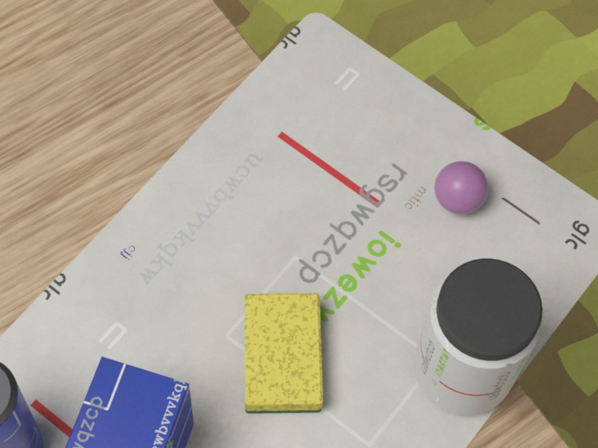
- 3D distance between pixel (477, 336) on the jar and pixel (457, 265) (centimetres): 17.2
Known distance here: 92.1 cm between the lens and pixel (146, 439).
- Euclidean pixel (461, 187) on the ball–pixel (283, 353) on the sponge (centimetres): 19.3
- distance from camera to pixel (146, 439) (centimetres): 92.1
